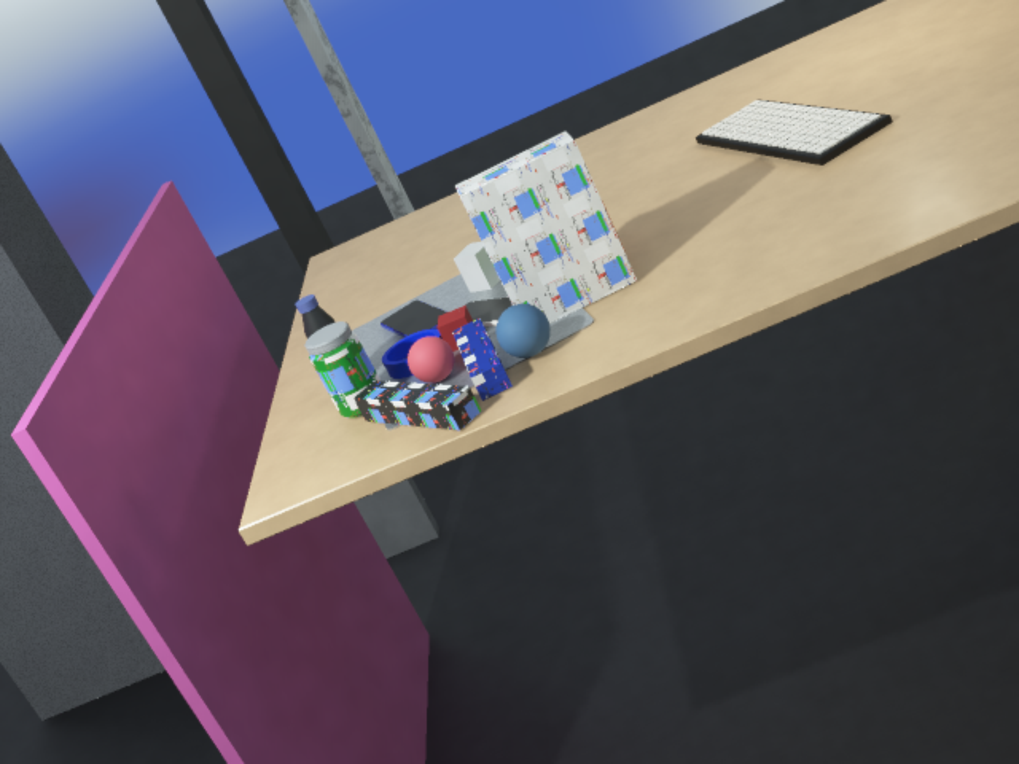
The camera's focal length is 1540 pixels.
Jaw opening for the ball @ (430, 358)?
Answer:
6 cm
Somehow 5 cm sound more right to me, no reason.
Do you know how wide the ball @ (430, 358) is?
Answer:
6 cm
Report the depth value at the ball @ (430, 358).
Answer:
205 cm
